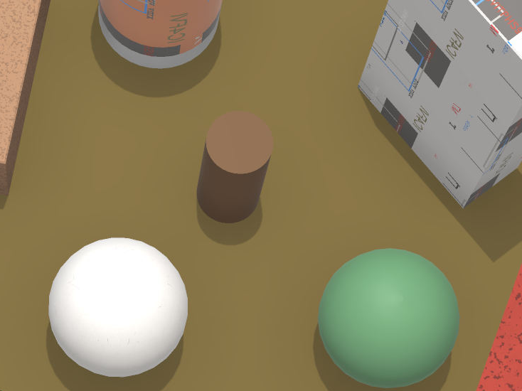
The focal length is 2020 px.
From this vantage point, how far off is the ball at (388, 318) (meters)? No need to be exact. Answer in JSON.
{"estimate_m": 0.93}
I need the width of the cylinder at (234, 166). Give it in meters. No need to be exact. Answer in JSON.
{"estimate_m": 0.03}
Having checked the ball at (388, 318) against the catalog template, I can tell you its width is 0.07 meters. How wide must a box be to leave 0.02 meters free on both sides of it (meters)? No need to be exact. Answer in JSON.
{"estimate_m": 0.11}
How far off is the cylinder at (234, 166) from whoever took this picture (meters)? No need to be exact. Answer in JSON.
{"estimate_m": 1.02}
